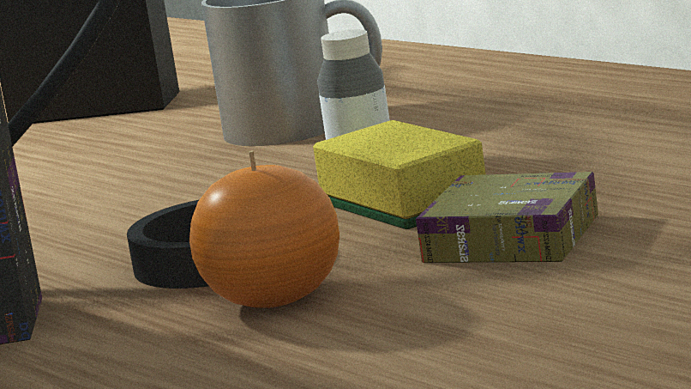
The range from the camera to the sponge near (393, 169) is 1067 millimetres.
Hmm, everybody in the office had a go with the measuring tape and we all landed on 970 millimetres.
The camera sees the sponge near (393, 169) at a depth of 970 millimetres.
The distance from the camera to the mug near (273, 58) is 1174 millimetres.
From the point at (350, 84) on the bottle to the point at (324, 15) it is 136 millimetres.
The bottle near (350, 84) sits 1073 millimetres from the camera.
